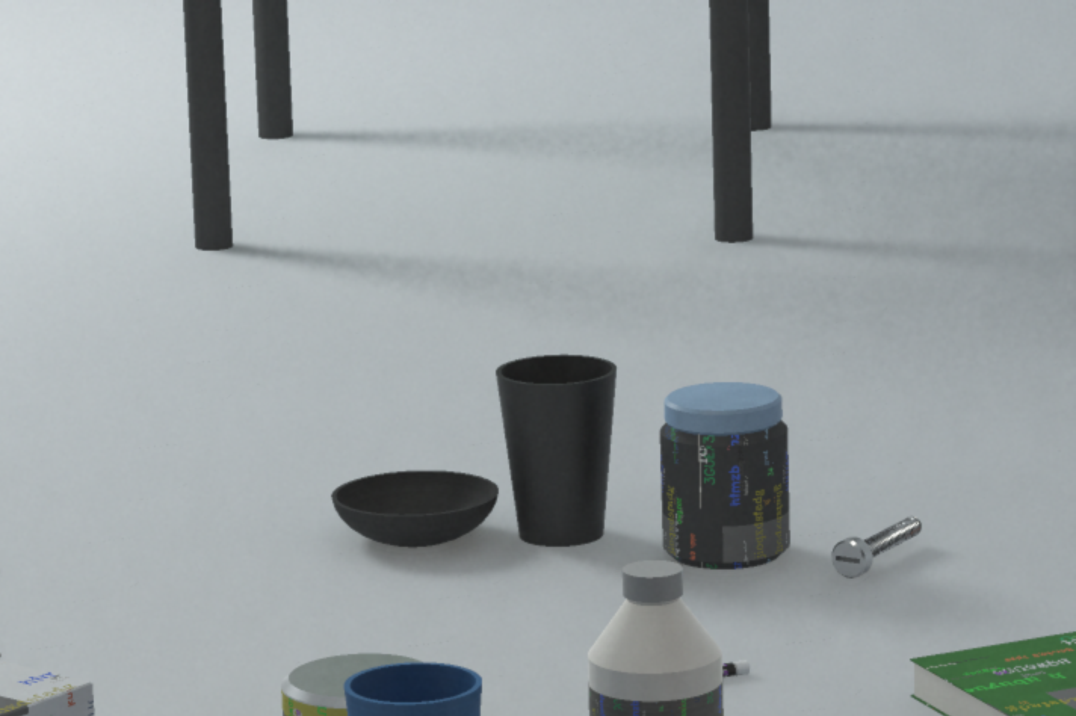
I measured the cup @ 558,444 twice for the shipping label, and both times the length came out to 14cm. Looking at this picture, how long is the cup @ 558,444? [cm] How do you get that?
Actual size = 14.0 cm (given)
So the length is 14.0 cm.
